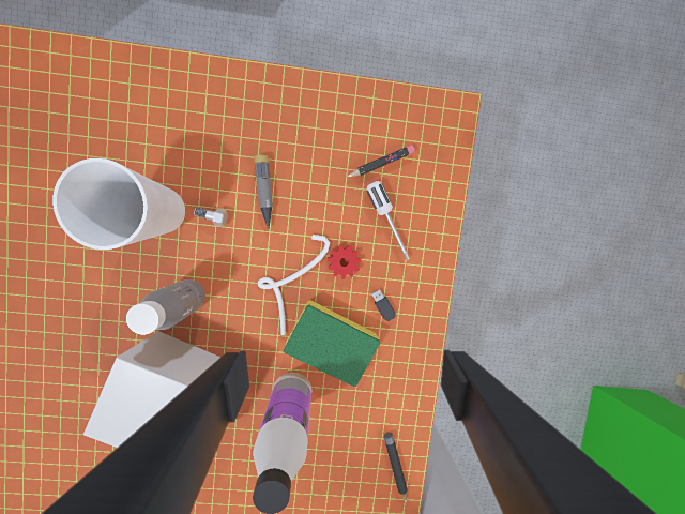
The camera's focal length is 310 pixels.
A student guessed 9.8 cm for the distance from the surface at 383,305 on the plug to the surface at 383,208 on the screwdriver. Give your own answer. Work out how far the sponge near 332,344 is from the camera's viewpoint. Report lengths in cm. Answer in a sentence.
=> The sponge near 332,344 sits about 38.4 cm away.
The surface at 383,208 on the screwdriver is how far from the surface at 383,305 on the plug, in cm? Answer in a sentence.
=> My estimate is 12.5 cm.
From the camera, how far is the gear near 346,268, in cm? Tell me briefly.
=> 39.5 cm, roughly.
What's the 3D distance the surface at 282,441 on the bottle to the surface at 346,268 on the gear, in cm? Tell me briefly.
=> Close to 19.9 cm.
